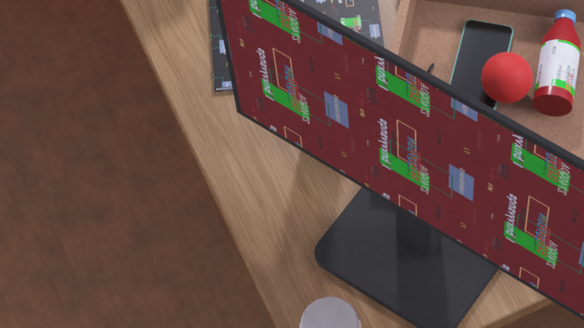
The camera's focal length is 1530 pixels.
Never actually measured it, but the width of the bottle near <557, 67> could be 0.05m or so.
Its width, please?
Around 0.06m.
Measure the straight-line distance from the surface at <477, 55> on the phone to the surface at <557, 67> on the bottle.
Around 0.13m.
